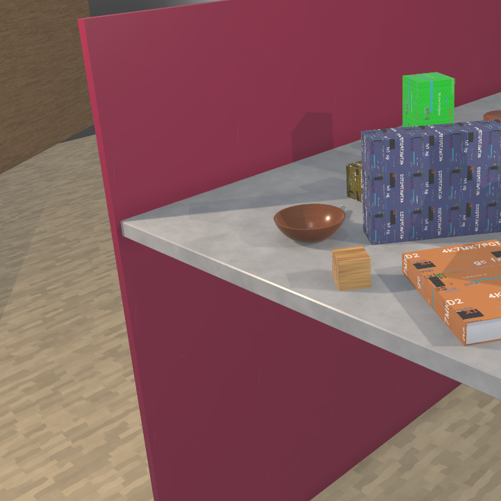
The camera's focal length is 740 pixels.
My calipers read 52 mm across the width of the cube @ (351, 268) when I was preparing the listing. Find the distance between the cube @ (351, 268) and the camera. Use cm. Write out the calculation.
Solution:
Actual size ≈ 5.2 cm (as stated)
Edges: (332, 270), (370, 266)
Apparent size = √((370 − 332)² + (270 − 266)²) = 38 px
Depth = focal length × actual size ÷ apparent size = 740 × 5.2 ÷ 38 = 101.3 cm
